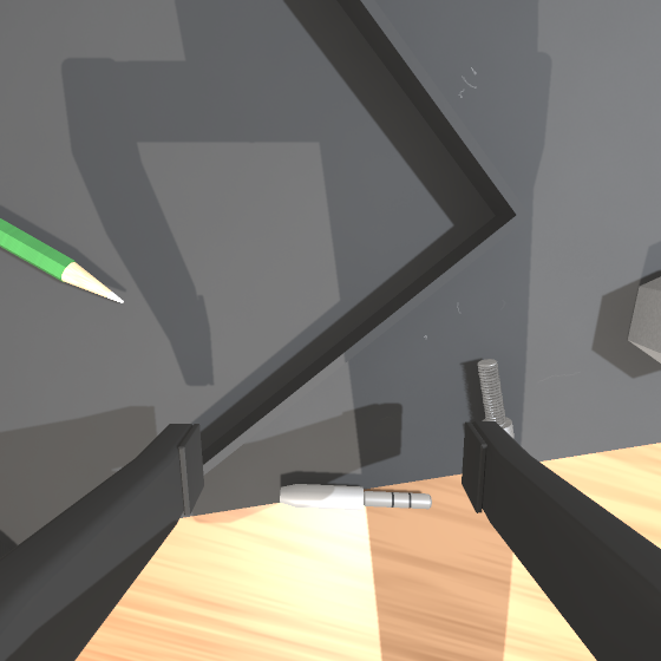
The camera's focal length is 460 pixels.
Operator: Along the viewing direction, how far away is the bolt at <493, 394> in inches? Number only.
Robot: 7.3
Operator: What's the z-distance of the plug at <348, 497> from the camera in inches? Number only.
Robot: 7.8
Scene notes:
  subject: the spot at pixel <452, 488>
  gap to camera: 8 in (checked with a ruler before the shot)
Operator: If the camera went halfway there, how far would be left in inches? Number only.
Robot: 4
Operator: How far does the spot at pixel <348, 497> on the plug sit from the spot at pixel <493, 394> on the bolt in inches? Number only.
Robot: 2.9
